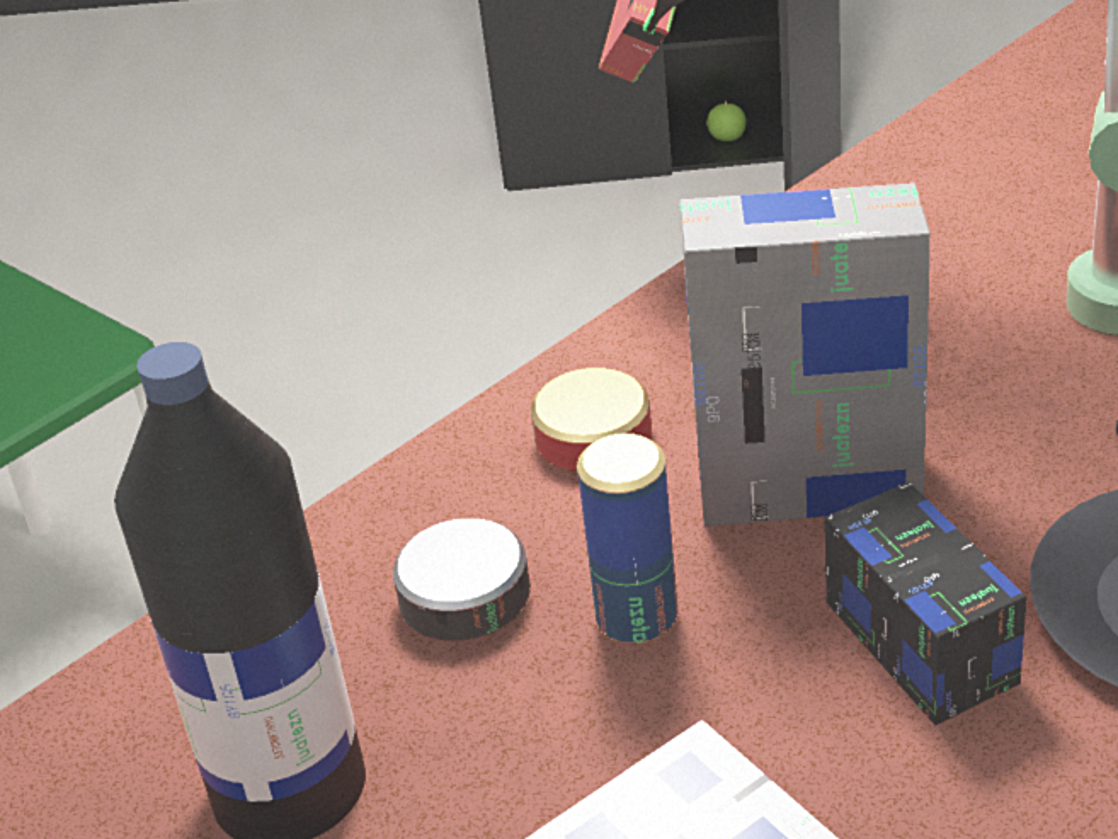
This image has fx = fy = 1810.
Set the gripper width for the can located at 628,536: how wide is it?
5 cm.

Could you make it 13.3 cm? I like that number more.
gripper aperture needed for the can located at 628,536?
5 cm.

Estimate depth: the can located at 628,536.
108.6 cm.

